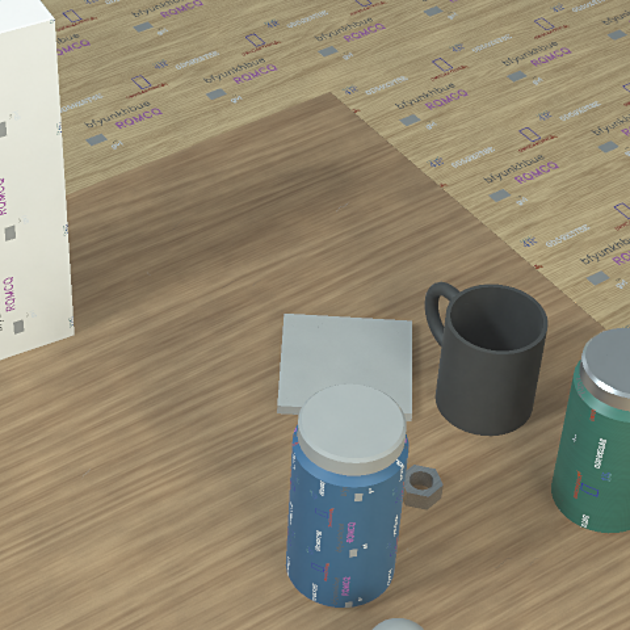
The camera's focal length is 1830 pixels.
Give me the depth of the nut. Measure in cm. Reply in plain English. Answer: The nut is at a depth of 120.9 centimeters.
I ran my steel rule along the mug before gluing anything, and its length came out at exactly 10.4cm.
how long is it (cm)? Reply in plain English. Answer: The true length of the mug, not its pixel size, is 10.4 centimeters.
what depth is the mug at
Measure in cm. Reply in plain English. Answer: Relative to the camera, the mug sits at a depth of 122.7 centimeters.
